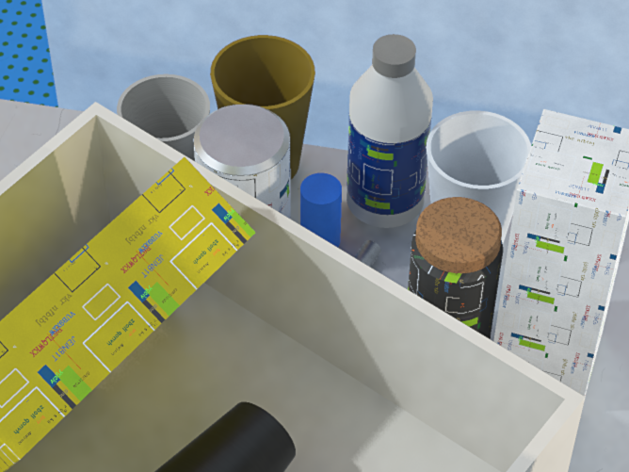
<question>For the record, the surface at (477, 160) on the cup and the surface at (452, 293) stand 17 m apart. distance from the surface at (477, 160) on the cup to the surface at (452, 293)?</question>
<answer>Roughly 17 cm. The 17 m figure must have the wrong number or unit.</answer>
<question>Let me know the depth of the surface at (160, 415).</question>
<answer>114.2 cm</answer>
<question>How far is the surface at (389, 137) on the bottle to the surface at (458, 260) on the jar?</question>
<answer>14.7 cm</answer>
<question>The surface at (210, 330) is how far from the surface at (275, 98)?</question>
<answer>19.8 cm</answer>
